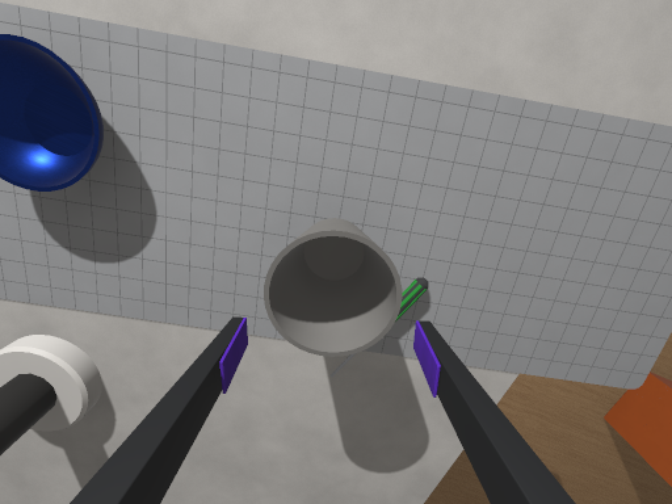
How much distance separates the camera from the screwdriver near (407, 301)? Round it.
26 centimetres.
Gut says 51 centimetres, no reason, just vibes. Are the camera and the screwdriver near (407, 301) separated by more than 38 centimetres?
No.
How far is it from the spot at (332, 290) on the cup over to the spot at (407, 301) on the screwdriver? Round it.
6 centimetres.
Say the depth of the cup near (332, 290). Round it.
25 centimetres.
